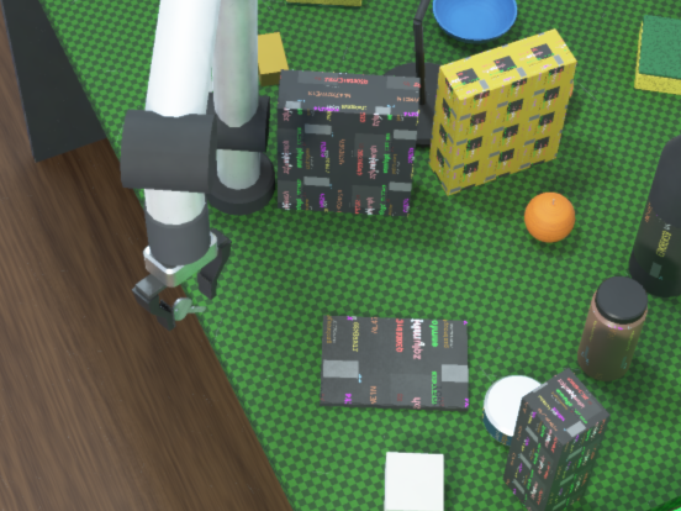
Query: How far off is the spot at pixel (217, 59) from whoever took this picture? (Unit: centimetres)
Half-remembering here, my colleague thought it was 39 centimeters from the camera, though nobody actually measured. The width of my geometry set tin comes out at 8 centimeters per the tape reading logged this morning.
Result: 203 centimeters
